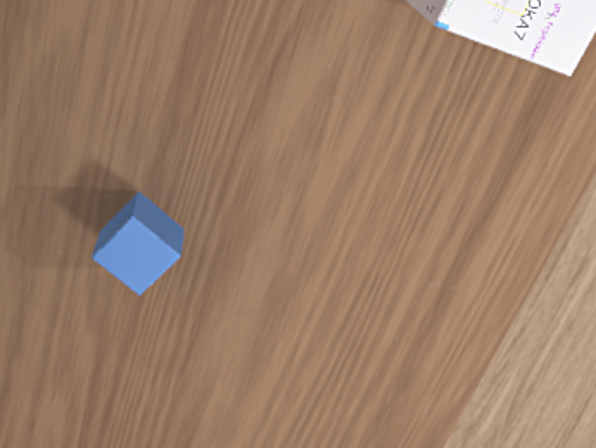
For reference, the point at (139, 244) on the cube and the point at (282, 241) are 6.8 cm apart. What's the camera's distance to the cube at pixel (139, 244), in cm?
around 31.2 cm
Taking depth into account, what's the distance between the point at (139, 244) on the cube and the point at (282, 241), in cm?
6.8 cm
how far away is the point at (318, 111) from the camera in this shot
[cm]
around 32.2 cm
